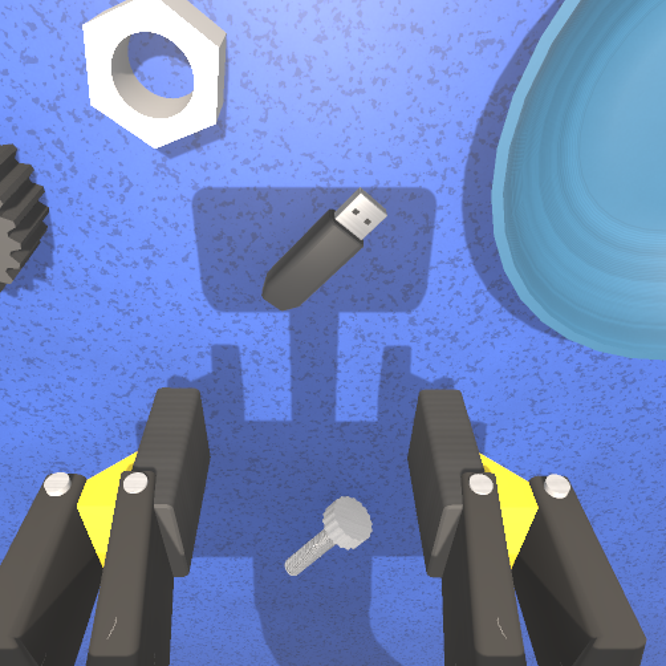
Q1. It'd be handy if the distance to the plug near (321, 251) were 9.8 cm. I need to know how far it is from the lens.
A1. 17.9 cm

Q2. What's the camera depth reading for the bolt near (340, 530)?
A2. 26.7 cm

